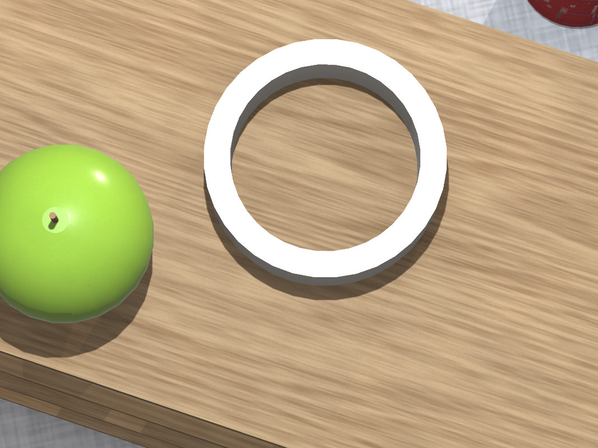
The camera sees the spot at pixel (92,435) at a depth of 134cm.
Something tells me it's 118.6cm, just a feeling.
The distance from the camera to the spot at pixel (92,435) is 134cm.
